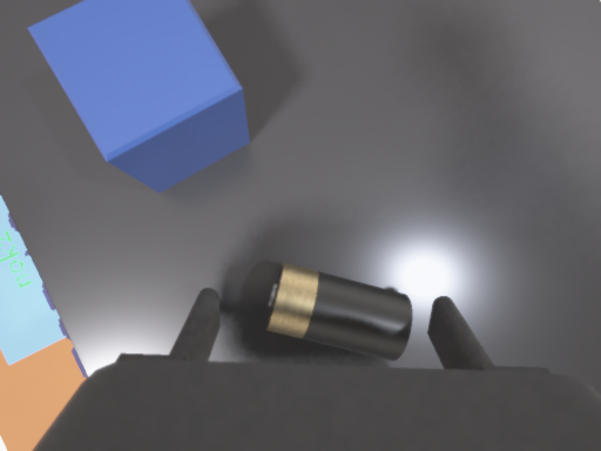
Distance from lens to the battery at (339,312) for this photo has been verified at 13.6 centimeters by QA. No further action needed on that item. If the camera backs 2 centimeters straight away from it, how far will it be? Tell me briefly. That would be 15.6 centimeters.
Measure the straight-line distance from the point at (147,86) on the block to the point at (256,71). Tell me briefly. It comes to 7.1 centimeters.
